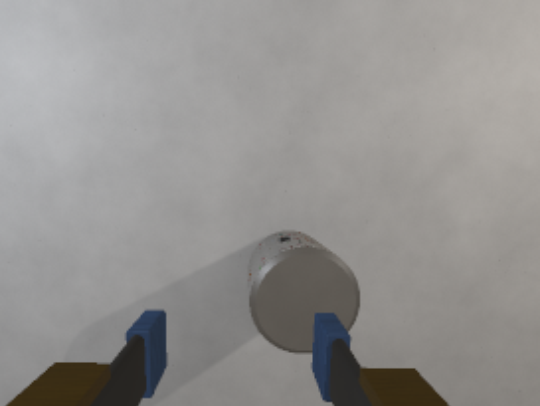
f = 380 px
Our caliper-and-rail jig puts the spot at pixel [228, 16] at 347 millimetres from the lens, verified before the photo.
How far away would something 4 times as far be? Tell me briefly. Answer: Going by the figure you gave, it's 1388 millimetres.
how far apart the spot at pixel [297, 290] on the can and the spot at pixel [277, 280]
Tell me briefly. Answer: It comes to 15 millimetres.
